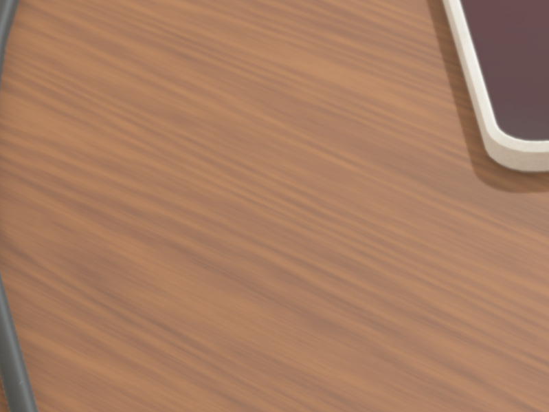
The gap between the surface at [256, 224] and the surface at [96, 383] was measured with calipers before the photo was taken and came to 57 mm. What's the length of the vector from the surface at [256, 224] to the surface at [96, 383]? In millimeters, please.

57 mm

